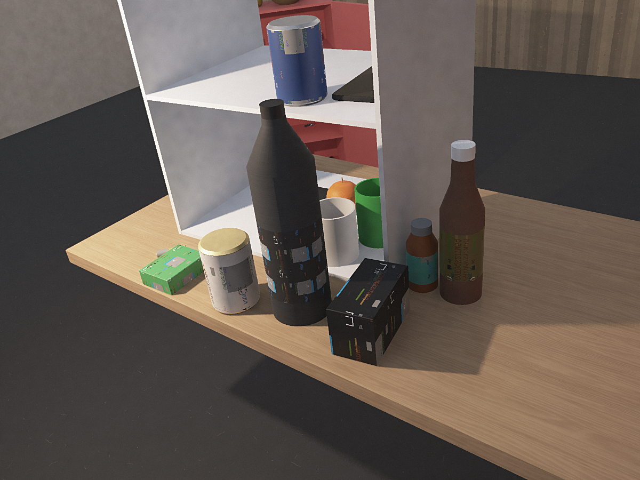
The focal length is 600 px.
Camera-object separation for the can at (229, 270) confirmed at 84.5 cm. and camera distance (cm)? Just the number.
84.5
